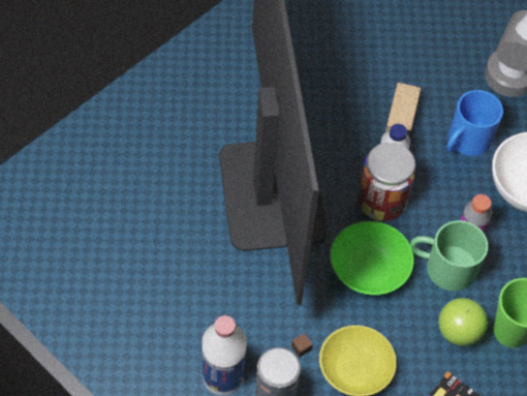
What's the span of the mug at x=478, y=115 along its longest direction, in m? 0.12 meters
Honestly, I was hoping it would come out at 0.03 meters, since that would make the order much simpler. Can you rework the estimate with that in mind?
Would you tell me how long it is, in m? 0.12 meters
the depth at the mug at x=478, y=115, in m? 2.22 meters
